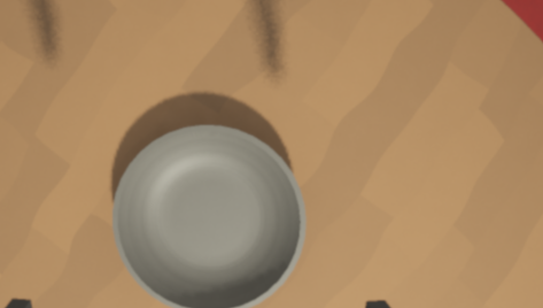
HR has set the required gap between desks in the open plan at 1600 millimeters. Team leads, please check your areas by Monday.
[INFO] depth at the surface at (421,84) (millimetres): 248
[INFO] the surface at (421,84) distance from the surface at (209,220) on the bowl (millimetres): 147
